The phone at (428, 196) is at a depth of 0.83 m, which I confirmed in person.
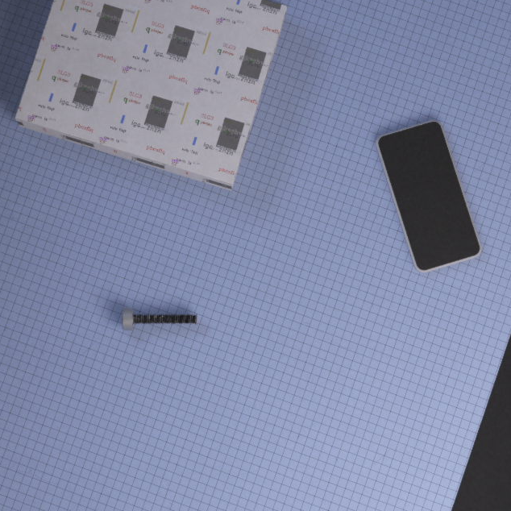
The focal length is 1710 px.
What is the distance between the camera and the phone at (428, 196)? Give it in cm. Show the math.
Distance from the camera: about 83.0 cm (given)
There's nothing to calculate: the depth is 83.0 cm.
